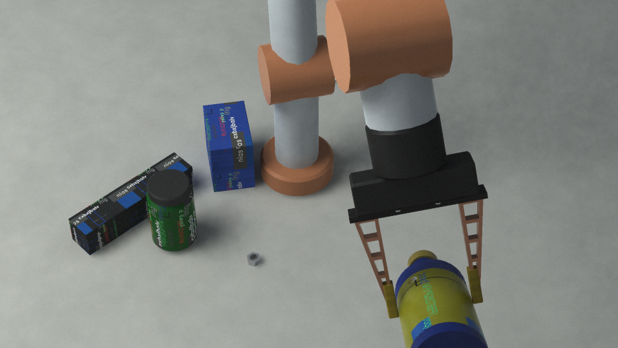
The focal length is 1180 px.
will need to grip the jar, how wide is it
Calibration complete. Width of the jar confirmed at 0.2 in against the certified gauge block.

That 0.2 in doesn't fit this picture. I'd estimate 0.2 feet.

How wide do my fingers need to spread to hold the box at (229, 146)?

~0.2 feet.

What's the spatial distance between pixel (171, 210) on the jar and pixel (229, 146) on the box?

~0.4 feet.

